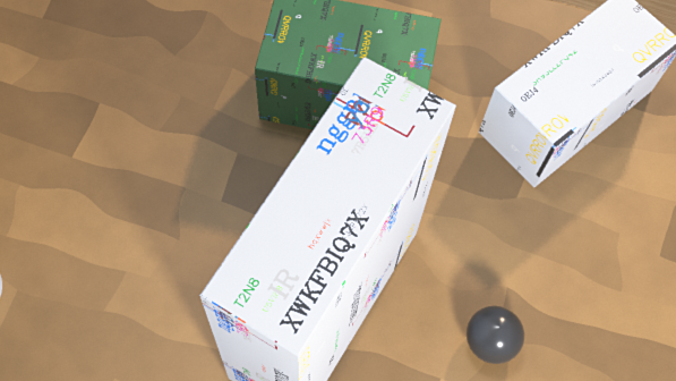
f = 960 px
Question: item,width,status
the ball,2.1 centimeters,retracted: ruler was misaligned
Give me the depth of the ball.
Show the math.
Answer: Actual size ≈ 3.8 cm
Opposite edges: (467, 335), (523, 335)
Size in pixels = 523 - 467 = 56 px
Depth = focal length * actual size / size in pixels = 960 * 3.8 / 56 = 65.1 cm
